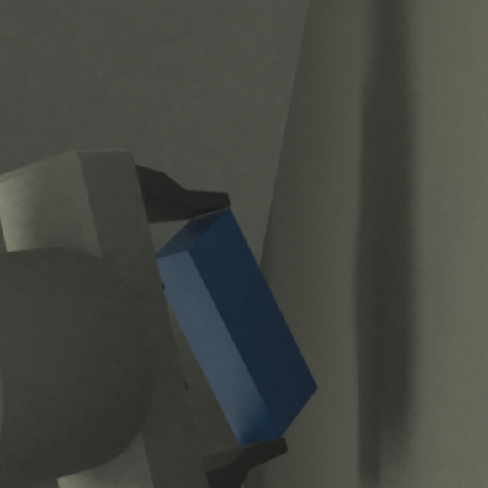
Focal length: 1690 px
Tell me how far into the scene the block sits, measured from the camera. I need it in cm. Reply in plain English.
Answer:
60.3cm.
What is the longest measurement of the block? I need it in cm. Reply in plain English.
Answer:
around 8.3cm
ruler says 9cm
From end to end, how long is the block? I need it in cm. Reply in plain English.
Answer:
I'll go with the given 9cm.
